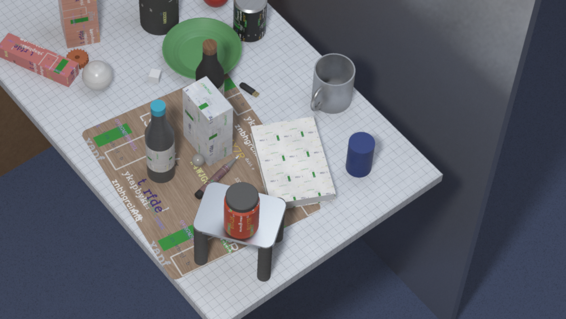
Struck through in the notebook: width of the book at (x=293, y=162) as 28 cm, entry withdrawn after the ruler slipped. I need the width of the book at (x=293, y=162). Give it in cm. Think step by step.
Distance ≈ 319.3 cm
Edge pixels: (260, 171), (324, 155)
Span in pixels = √((324 − 260)² + (171 − 155)²) = 66 px
Focal length ≈ 1520 px
Actual span = distance × span in pixels ÷ focal length = 319.3 × 66 ÷ 1520 = 13.9 cm
